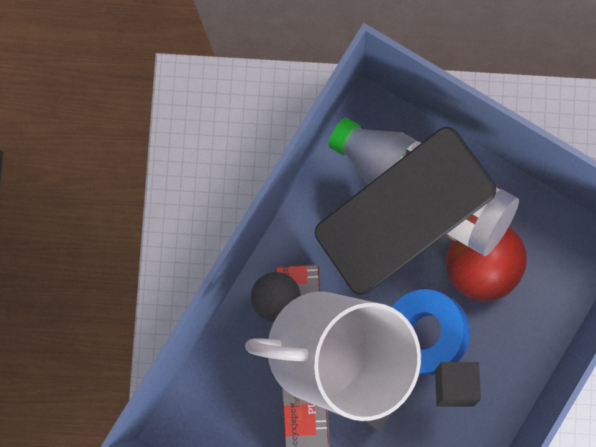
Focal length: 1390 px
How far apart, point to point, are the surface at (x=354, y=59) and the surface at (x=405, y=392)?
284 mm
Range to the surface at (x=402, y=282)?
1269 mm
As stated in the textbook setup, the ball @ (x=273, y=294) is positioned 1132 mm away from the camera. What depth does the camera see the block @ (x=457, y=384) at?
1137 mm
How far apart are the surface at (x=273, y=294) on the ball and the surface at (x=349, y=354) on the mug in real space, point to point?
85 mm
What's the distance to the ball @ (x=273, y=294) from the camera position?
1132 mm
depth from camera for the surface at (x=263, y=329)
1269 mm
